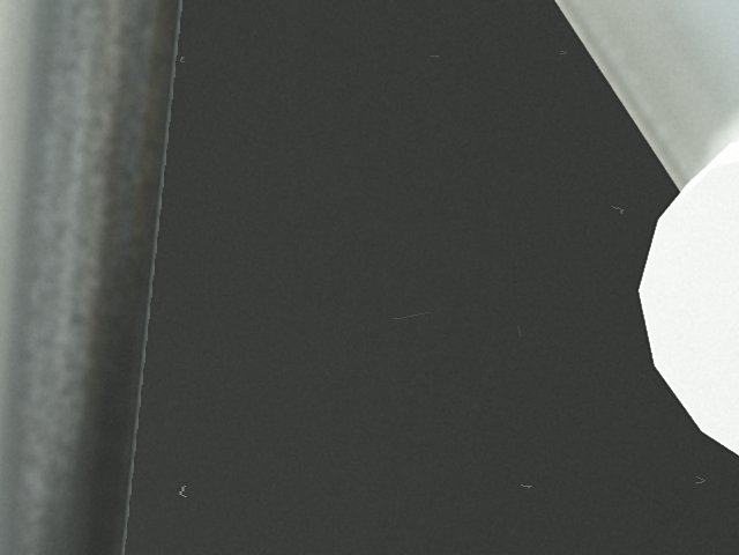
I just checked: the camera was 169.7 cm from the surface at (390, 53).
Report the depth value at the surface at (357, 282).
around 142.5 cm

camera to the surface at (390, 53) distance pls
169.7 cm

